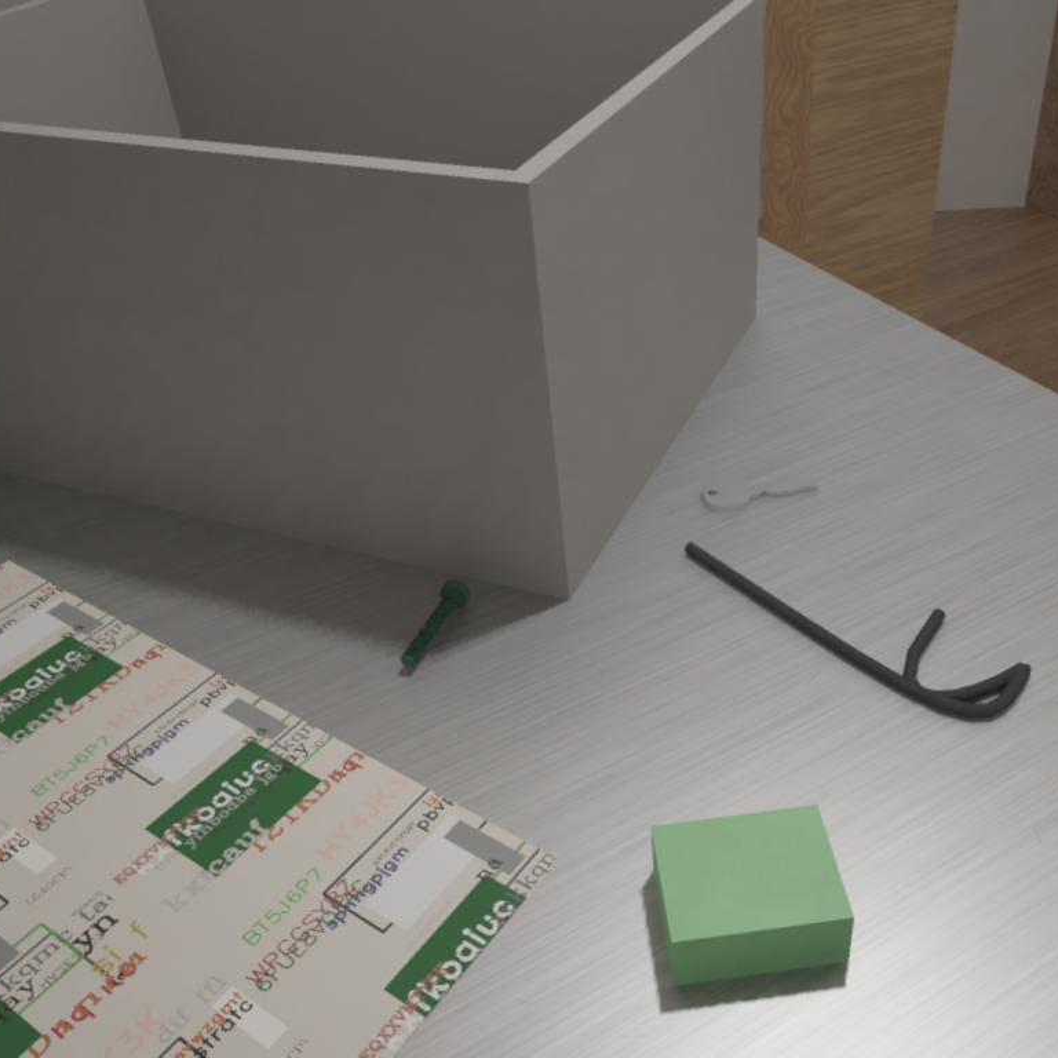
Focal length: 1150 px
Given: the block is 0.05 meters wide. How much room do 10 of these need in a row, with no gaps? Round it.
That comes to 0.5 meters.

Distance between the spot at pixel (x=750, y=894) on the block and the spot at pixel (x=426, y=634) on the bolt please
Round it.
It comes to 0.16 meters.

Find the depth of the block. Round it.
It's 0.31 meters away.

